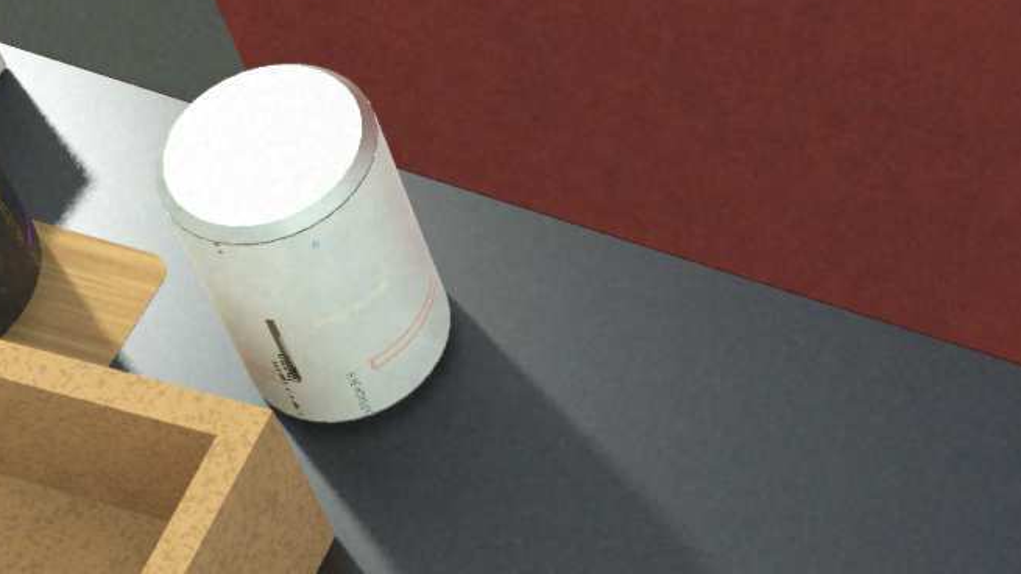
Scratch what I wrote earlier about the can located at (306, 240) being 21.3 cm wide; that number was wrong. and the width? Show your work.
Depth ≈ 87.5 cm
Edge pixels: (207, 294), (406, 194)
Size in pixels = sqrt((406 - 207)^2 + (294 - 194)^2) = 223 px
Focal length ≈ 2680 px
Physical size = depth * size in pixels / focal length = 87.5 * 223 / 2680 = 7.3 cm
